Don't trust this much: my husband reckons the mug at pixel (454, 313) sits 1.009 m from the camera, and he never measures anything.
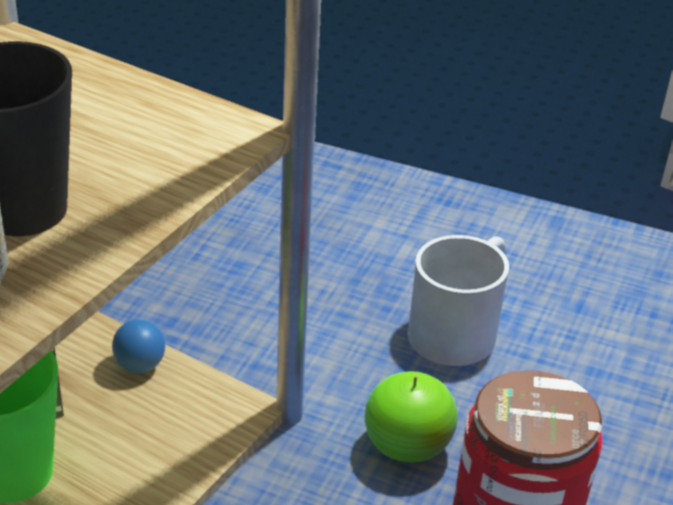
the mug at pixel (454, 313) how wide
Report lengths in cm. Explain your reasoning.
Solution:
Depth ≈ 104.2 cm
Opposite edges: (413, 294), (502, 304)
Size in the image = √((502 − 413)² + (304 − 294)²) = 90 px
Focal length ≈ 1320 px
Actual size = depth × size in the image ÷ focal length = 104.2 × 90 ÷ 1320 = 7.1 cm
